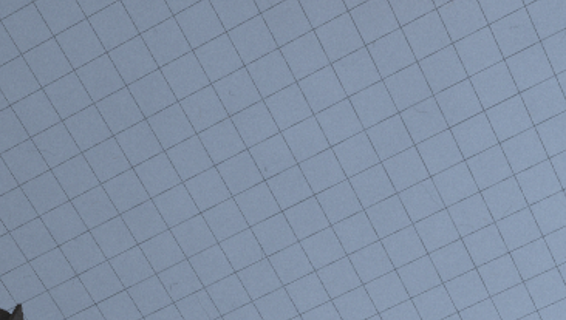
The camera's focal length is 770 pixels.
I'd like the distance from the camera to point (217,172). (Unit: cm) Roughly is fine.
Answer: 44
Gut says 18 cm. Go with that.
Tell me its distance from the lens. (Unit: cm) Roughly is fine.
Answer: 44
